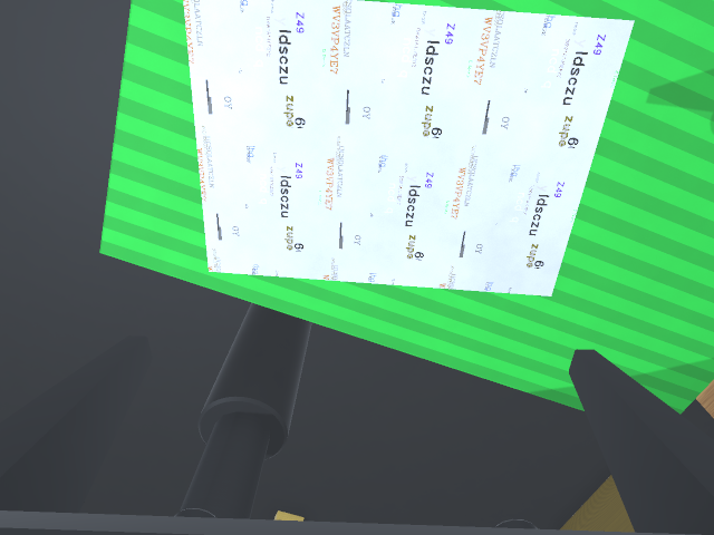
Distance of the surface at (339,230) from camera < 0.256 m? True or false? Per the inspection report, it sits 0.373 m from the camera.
False
